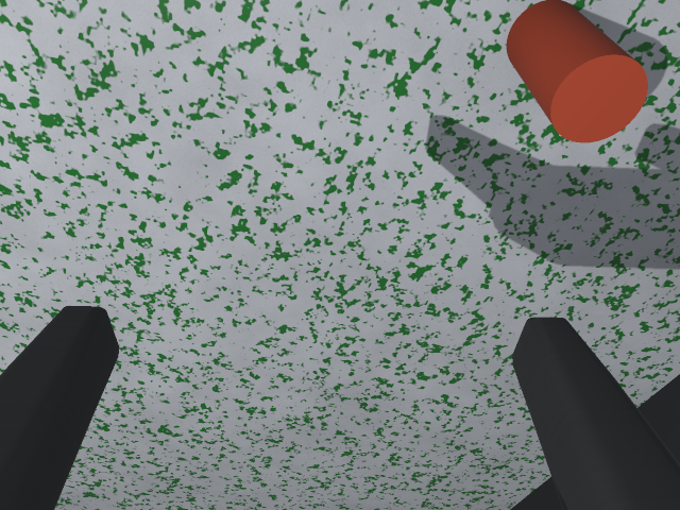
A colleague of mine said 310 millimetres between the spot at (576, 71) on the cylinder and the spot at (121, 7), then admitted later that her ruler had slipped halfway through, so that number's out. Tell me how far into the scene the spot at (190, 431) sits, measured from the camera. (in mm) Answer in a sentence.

I'd estimate 435 millimetres.

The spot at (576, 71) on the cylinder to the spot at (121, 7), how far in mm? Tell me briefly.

Just about 180 millimetres.

